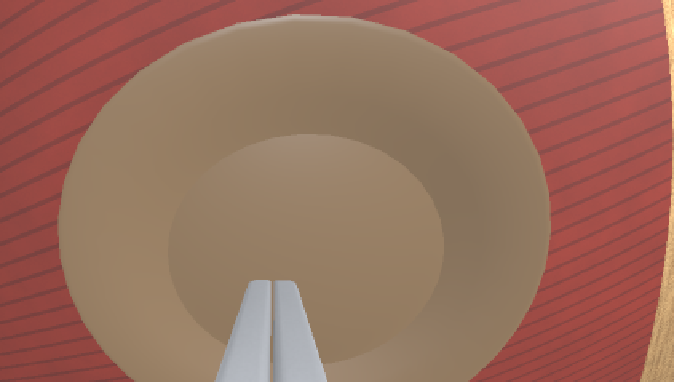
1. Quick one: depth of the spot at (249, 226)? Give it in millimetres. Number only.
209
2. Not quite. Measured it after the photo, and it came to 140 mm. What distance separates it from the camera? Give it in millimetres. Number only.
140
